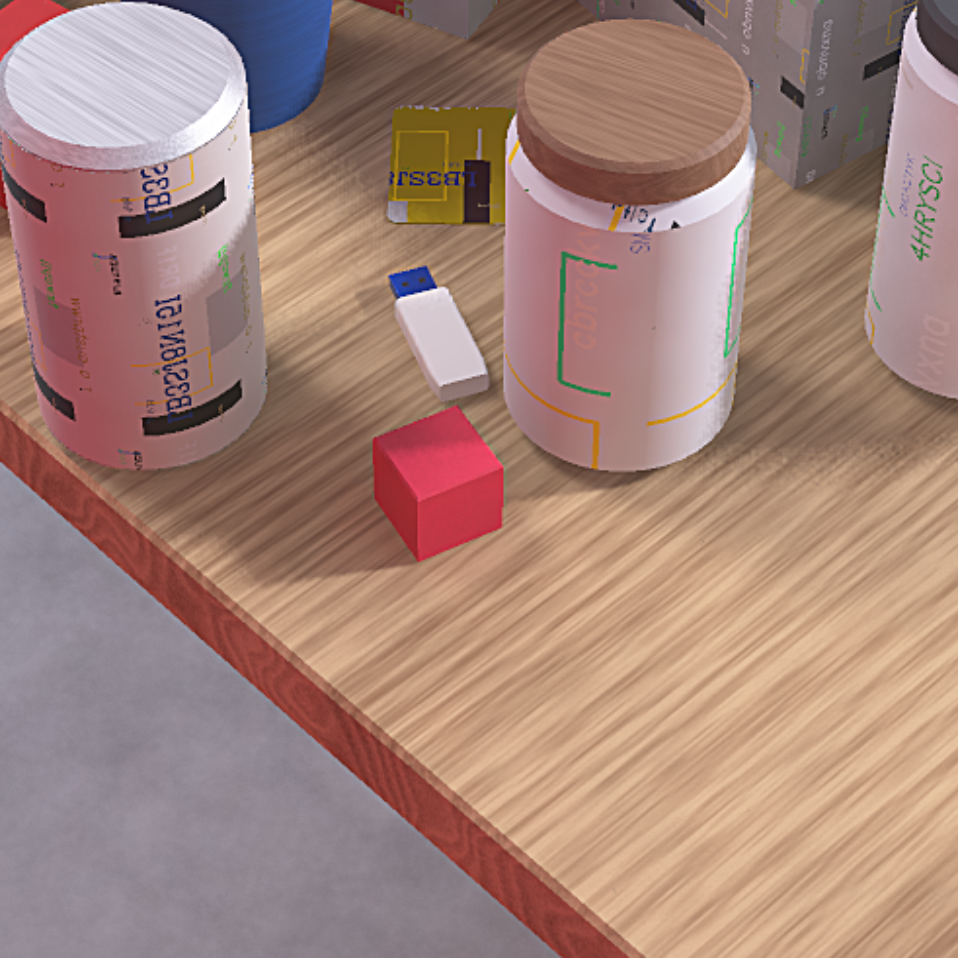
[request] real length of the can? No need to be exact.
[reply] ~0.13 metres.
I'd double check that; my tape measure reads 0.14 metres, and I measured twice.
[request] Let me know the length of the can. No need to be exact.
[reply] 0.14 metres.
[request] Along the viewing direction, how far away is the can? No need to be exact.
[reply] ~0.8 metres.
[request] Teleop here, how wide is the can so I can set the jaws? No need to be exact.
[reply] ~0.07 metres.
